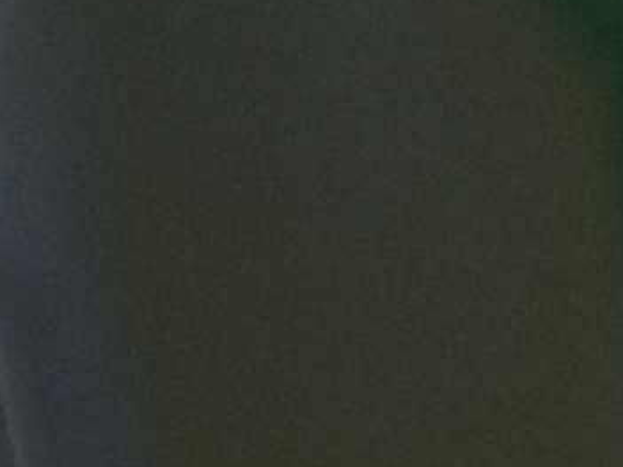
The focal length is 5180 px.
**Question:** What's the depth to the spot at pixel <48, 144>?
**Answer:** Around 610 mm

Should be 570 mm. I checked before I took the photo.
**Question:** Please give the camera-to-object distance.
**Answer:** 570 mm

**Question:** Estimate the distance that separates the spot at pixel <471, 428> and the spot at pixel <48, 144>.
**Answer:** Around 58 mm

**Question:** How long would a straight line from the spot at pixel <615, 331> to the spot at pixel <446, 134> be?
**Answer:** Around 43 mm

